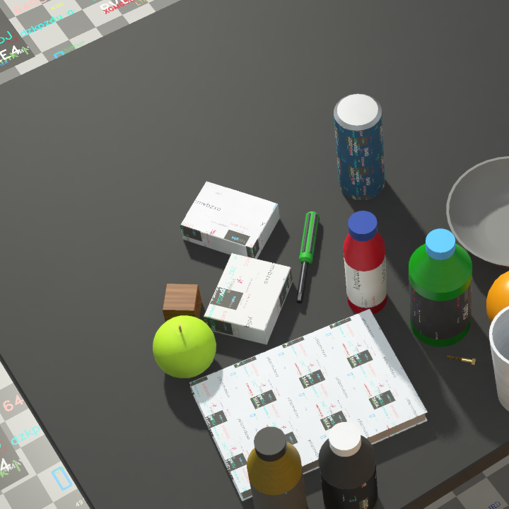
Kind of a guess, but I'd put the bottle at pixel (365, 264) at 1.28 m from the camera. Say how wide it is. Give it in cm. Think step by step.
Distance from the camera ≈ 167.6 cm
Edge pixels: (344, 263), (385, 261)
Span in pixels = √((385 - 344)² + (263 - 261)²) = 41 px
Focal length ≈ 1590 px
True span = distance from the camera · span in pixels / focal length = 167.6 · 41 / 1590 = 4.3 cm
